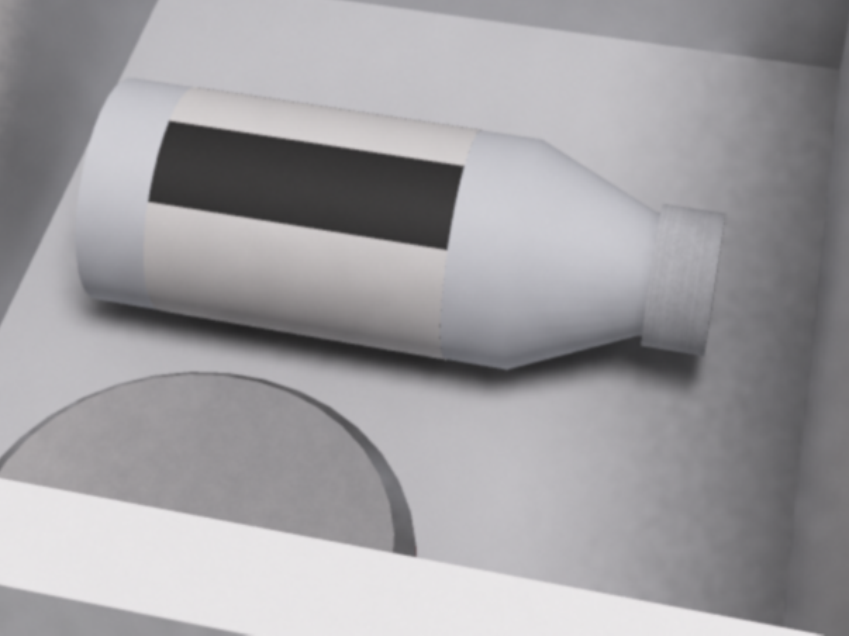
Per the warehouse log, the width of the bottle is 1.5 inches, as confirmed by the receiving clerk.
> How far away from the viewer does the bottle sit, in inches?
12.9 inches
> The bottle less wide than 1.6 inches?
yes
